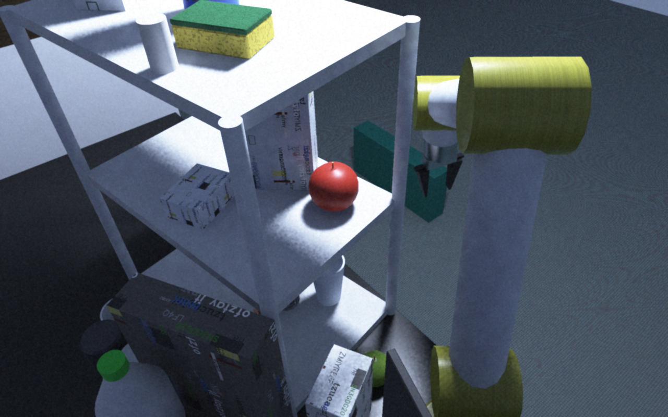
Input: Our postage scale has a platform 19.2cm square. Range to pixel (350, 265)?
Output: roughly 219.8cm
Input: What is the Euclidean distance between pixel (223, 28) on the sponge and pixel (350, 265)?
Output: roughly 176.7cm
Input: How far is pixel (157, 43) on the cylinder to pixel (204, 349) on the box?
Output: roughly 34.1cm
